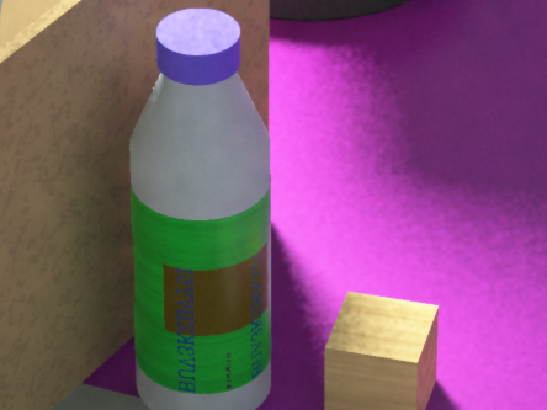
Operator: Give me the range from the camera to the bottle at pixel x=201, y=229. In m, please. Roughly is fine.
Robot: Along the camera's viewing axis, the bottle at pixel x=201, y=229 is 1.4 m out.
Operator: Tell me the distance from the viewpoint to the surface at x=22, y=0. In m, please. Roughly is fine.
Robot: The surface at x=22, y=0 sits 1.4 m from the camera.
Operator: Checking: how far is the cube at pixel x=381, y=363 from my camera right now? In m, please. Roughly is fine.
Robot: The distance from the camera to the cube at pixel x=381, y=363 is 1.4 m.
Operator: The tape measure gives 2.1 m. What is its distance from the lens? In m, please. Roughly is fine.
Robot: Along the camera's viewing axis, the cube at pixel x=381, y=363 is 2.1 m out.
